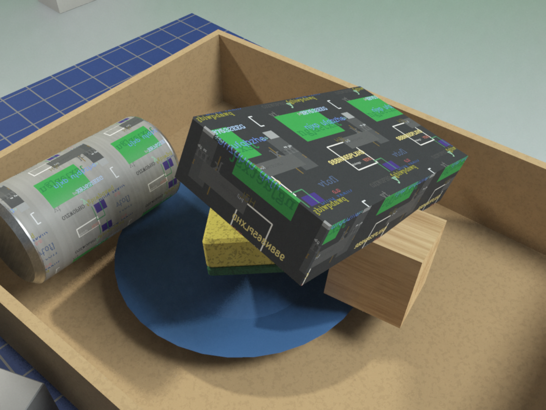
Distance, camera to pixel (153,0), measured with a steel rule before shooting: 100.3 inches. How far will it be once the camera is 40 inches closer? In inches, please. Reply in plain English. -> Going by the figure you gave, it's 60.3 inches.
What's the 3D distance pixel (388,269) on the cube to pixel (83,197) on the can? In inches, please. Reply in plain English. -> Straight line: 7.4 inches.
